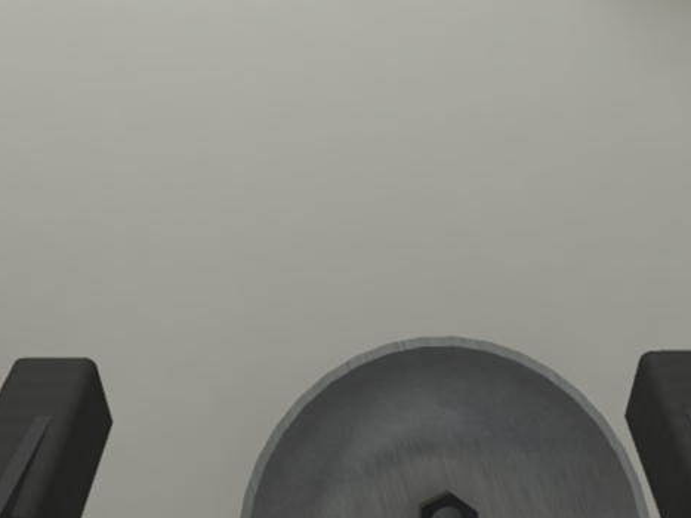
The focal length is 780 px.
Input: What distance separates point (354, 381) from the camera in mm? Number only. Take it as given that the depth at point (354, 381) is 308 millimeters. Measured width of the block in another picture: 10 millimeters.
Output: 308
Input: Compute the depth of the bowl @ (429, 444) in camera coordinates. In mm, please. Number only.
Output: 333
